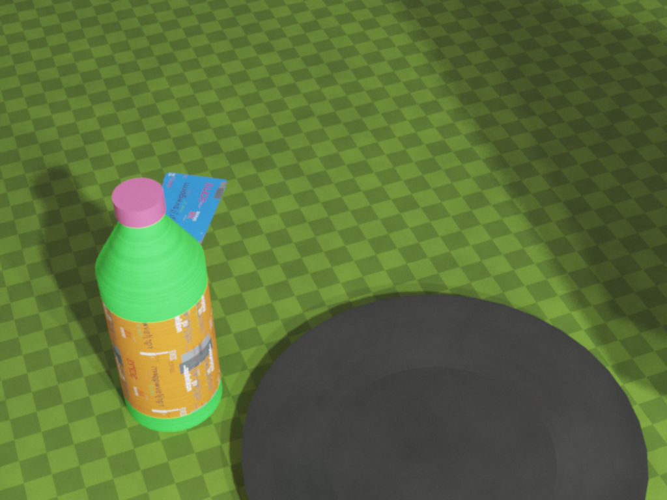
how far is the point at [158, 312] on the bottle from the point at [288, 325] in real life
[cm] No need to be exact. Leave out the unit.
17

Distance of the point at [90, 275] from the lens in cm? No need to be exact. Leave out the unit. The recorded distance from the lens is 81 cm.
81

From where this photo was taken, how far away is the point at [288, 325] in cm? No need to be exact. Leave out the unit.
77

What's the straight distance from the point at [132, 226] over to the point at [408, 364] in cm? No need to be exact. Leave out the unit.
22

